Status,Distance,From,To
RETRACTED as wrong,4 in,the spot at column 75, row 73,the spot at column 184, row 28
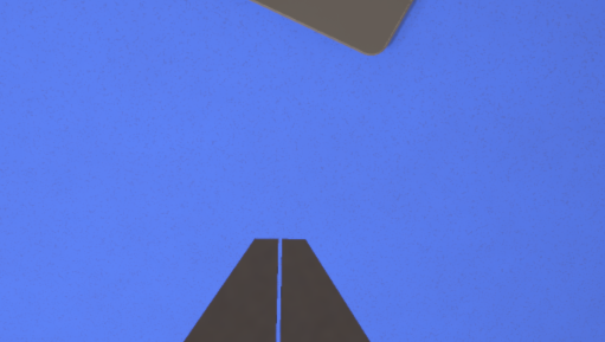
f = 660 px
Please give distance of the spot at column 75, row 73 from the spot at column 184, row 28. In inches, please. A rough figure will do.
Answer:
About 3 in apart.
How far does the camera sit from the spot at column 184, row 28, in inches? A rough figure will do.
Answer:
Its depth is about 17 in.
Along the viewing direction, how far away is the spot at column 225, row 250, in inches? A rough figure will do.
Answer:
Maybe 20 in.
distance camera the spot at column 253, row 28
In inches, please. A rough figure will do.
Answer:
Roughly 17 in.
